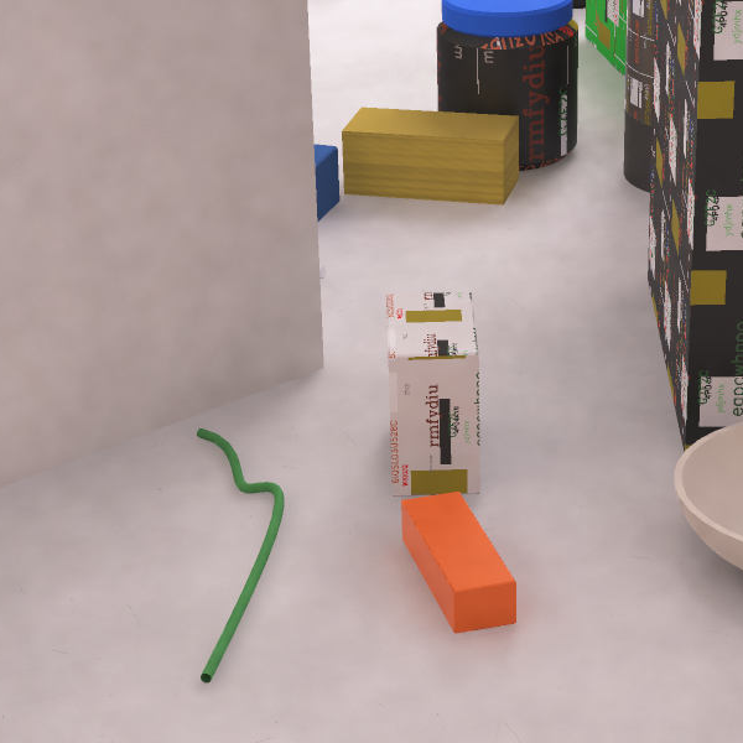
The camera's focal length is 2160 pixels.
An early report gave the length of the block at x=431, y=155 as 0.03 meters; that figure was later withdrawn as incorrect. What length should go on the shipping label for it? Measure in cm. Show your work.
Distance from the camera: about 122.6 cm
Opposite edges: (343, 151), (518, 160)
Size in pixels = sqrt((518 - 343)^2 + (160 - 151)^2) = 175 px
True size = distance from the camera * size in pixels / focal length = 122.6 * 175 / 2160 = 9.9 cm
